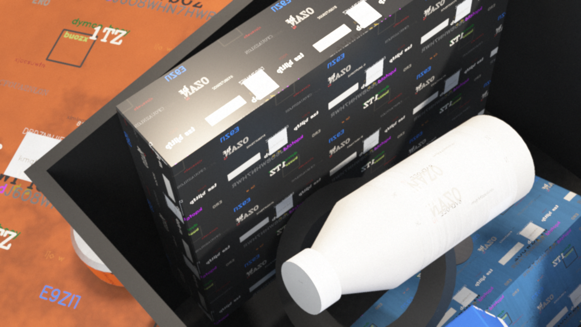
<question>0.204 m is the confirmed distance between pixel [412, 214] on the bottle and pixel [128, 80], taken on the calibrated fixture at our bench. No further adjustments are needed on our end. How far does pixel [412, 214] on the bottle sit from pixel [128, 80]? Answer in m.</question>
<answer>0.204 m</answer>
